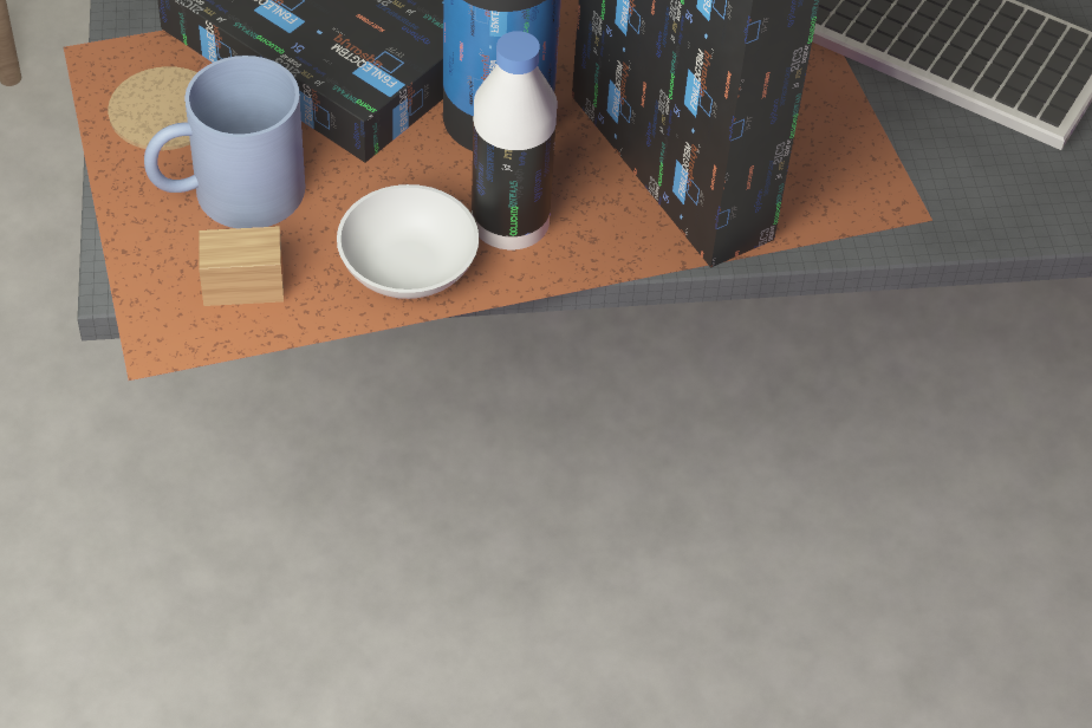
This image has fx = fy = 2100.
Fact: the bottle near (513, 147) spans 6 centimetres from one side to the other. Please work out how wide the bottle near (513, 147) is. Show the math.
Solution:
Real size: about 6.0 cm (given)
Answer: 6.0 cm
